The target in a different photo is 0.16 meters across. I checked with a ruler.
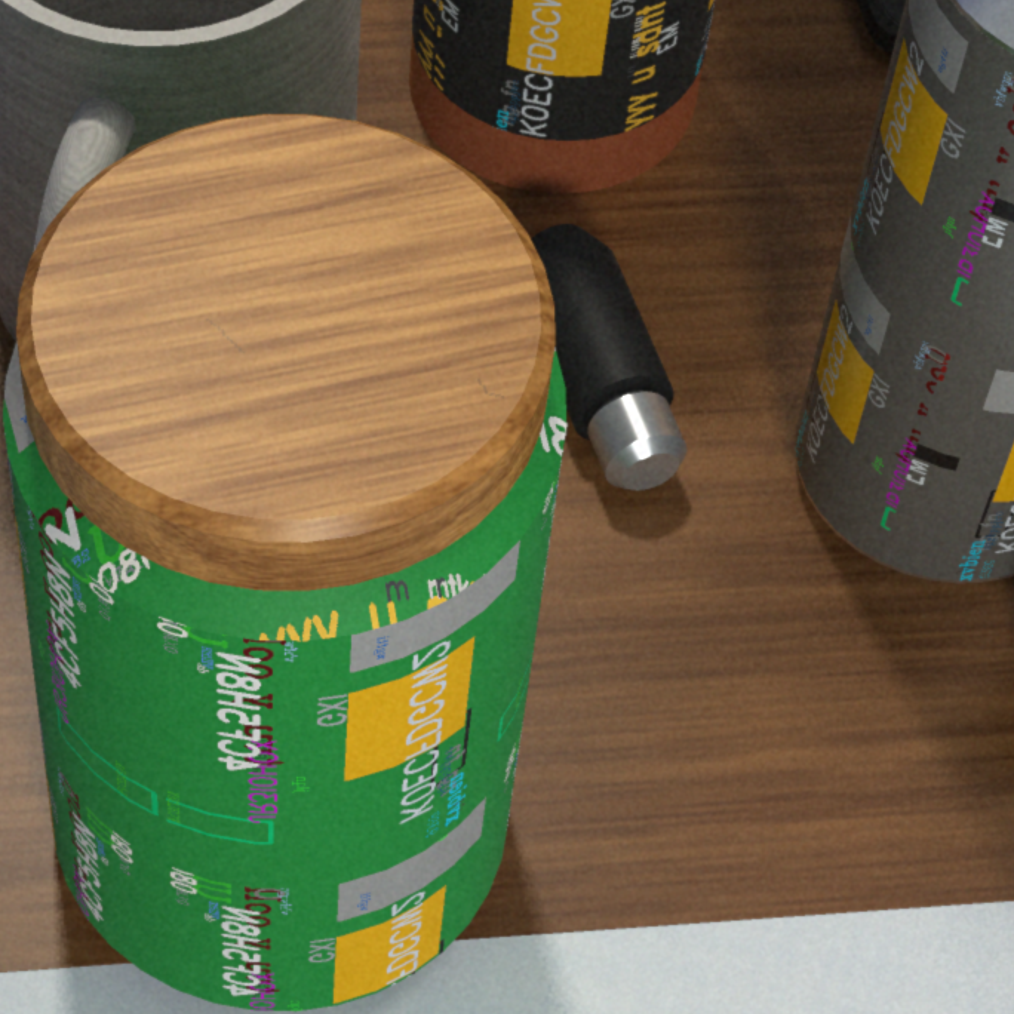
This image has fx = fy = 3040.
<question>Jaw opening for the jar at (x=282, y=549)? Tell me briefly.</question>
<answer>roughly 0.072 meters</answer>
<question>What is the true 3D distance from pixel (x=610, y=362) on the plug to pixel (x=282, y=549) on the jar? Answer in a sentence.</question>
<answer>I'd say 0.173 meters.</answer>
